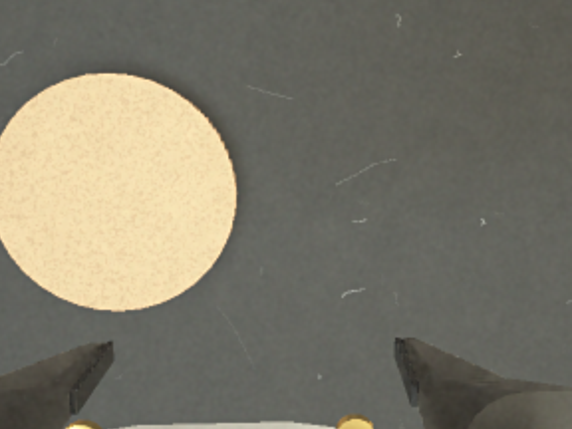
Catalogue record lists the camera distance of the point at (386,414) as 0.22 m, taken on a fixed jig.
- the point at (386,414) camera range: 0.22 m
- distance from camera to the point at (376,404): 0.219 m
